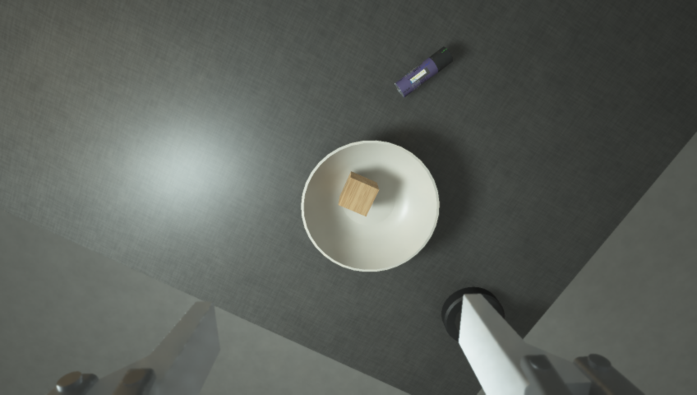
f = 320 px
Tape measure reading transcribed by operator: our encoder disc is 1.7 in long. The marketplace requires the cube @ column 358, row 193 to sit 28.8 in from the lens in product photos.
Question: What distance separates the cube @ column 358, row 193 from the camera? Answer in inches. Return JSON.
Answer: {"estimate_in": 15.7}

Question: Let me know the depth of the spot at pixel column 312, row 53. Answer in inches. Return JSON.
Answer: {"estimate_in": 15.6}

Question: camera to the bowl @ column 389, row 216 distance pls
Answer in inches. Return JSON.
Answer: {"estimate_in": 17.7}

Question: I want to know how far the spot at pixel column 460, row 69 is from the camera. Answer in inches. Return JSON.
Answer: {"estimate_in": 15.7}

